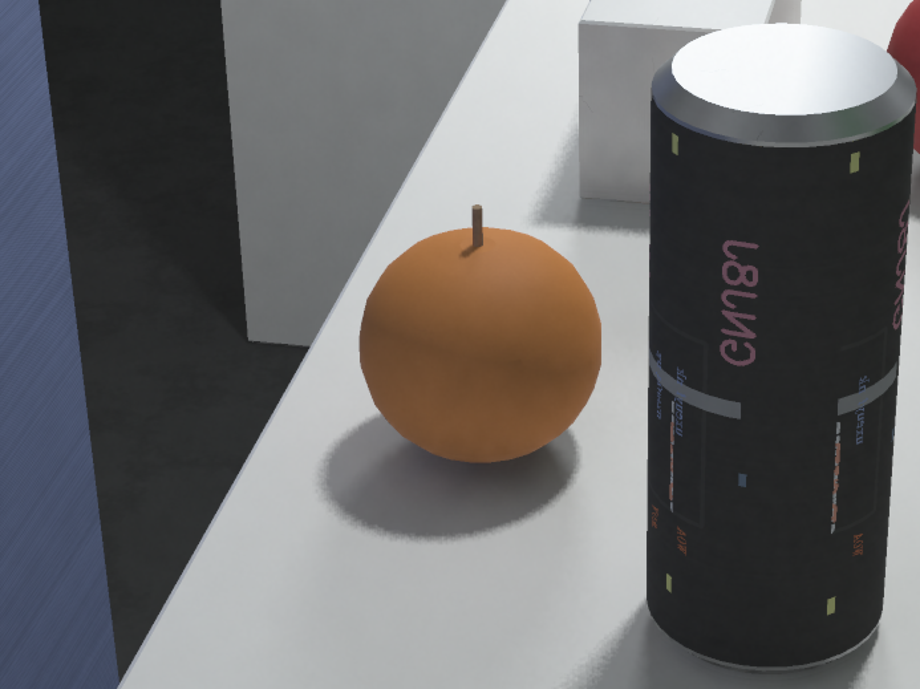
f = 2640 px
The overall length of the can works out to 139 mm.
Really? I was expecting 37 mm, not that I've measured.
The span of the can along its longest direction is 139 mm.
